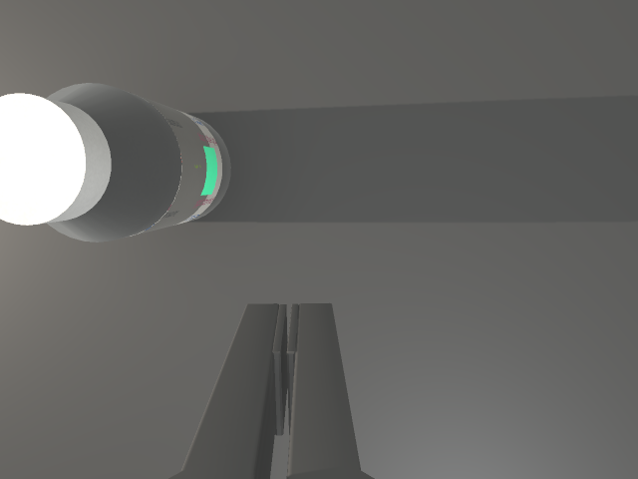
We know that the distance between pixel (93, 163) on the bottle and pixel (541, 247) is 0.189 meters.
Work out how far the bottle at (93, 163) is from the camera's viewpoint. Around 0.14 meters
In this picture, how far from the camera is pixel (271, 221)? Around 0.253 meters
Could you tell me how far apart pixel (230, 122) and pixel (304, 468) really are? Around 0.203 meters
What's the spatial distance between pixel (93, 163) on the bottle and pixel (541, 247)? 0.189 meters
